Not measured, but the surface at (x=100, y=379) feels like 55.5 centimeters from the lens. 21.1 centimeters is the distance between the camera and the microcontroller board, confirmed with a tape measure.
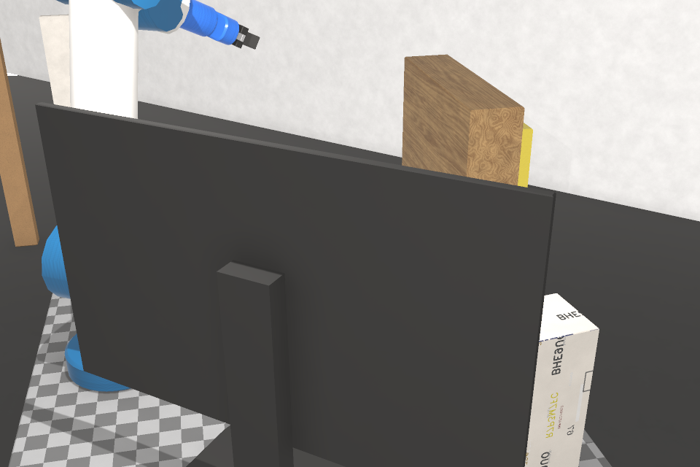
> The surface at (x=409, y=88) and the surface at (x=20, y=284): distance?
approx. 147.8 centimeters
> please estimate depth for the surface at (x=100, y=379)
approx. 98.5 centimeters
